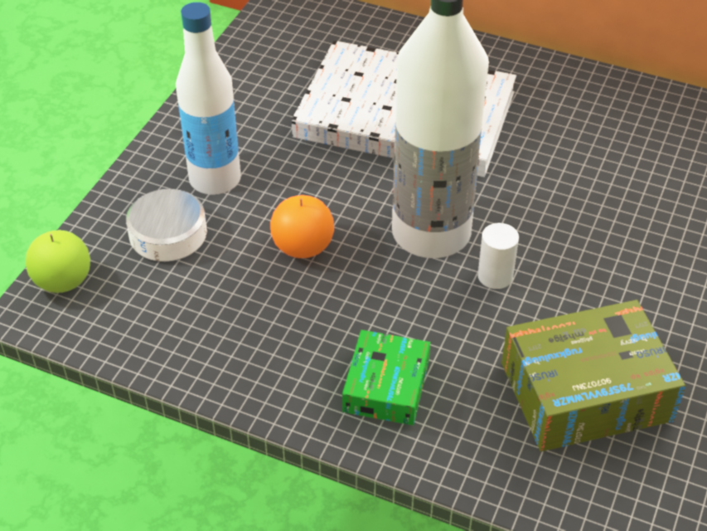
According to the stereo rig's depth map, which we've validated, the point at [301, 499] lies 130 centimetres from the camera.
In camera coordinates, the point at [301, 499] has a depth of 130 centimetres.
